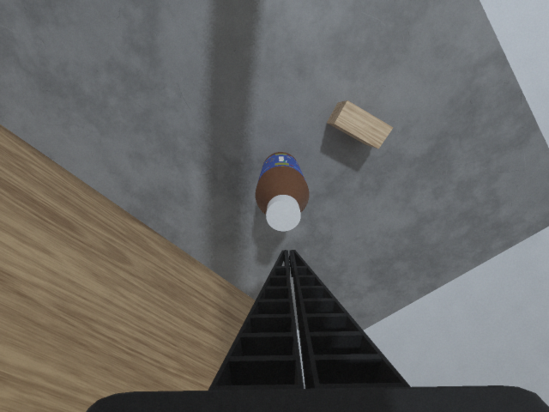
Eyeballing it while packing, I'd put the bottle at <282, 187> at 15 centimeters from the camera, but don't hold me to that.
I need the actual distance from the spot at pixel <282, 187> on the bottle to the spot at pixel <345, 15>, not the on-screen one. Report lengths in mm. 230 mm
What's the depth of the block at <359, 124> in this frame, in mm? 250 mm
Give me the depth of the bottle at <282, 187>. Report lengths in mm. 190 mm
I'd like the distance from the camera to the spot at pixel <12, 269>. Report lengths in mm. 397 mm
